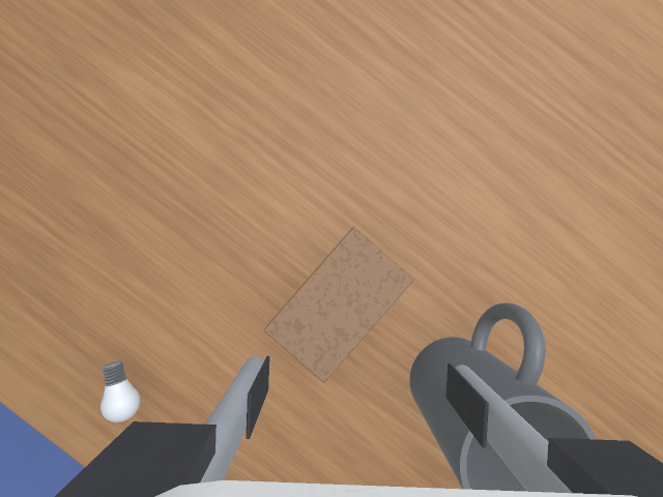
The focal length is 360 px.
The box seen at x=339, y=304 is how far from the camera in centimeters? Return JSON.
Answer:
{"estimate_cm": 25.4}
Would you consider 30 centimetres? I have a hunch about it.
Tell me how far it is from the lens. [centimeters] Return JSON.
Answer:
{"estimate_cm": 25.4}
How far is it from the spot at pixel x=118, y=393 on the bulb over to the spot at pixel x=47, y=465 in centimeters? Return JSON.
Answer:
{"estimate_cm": 48.4}
